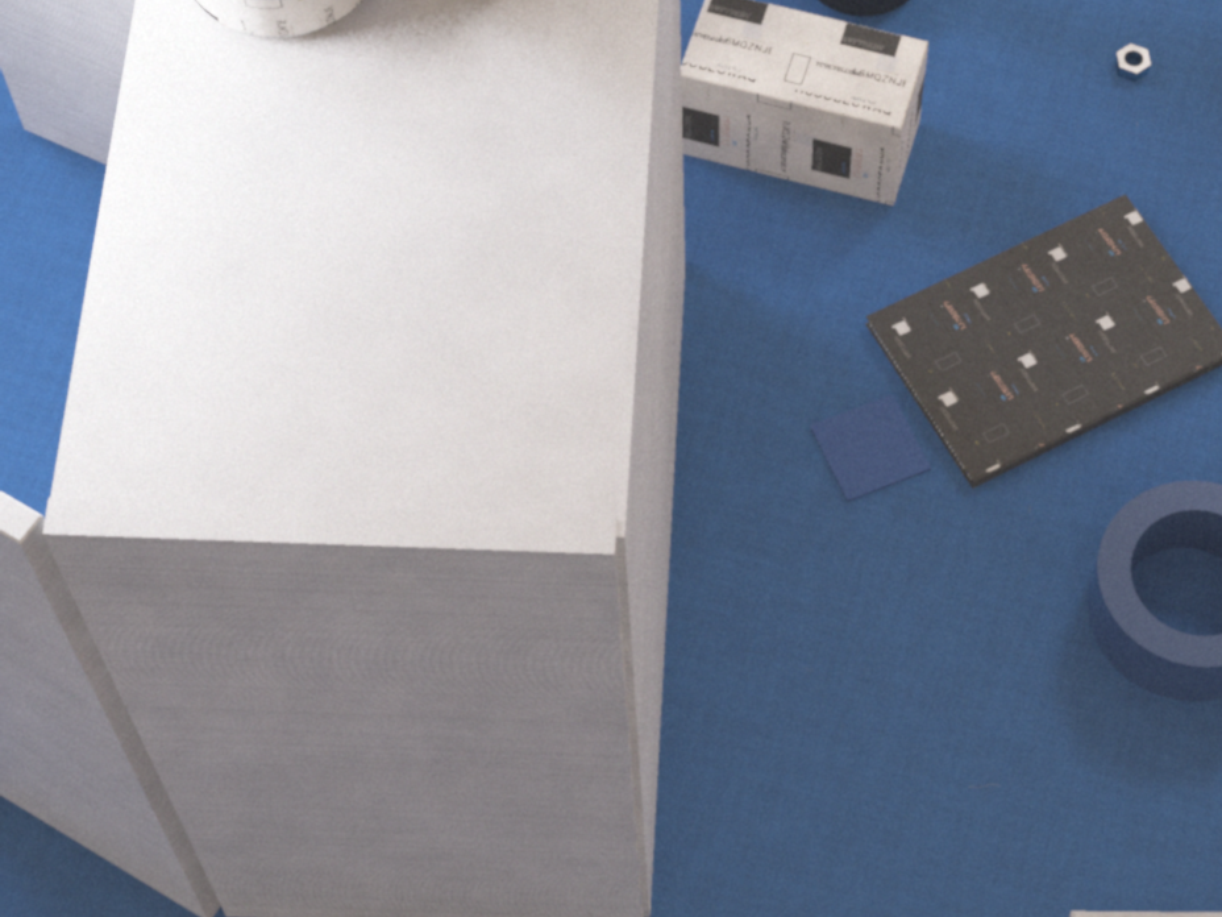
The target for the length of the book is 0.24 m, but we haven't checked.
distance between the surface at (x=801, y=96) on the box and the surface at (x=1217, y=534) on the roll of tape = 0.35 m
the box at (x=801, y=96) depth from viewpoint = 1.63 m
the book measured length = 0.18 m
